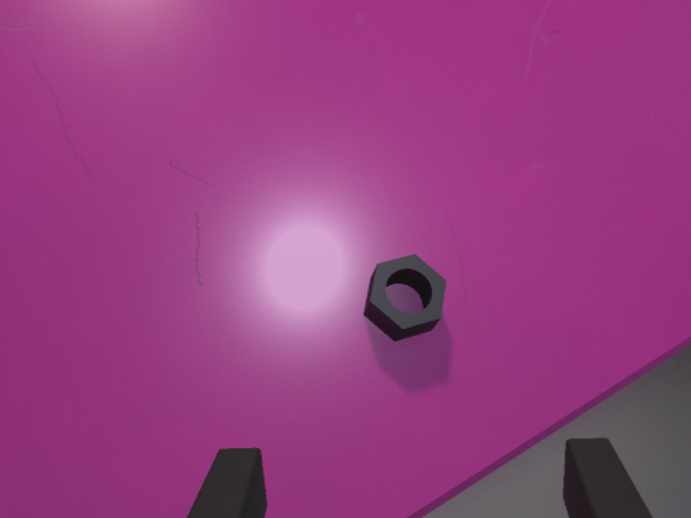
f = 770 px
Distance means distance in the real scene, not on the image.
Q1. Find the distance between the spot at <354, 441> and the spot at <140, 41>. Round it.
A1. 13 cm.

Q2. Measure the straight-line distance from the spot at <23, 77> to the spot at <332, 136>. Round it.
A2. 9 cm.

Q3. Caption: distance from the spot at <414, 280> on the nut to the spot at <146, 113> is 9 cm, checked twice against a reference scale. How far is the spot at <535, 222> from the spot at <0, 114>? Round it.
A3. 15 cm.

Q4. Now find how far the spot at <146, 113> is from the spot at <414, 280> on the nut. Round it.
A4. 9 cm.

